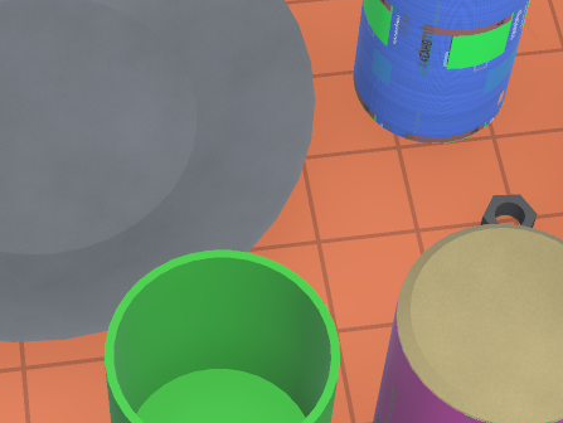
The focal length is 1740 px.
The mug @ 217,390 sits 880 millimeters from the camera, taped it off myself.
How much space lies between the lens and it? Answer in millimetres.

880 millimeters

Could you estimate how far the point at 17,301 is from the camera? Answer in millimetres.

886 millimeters

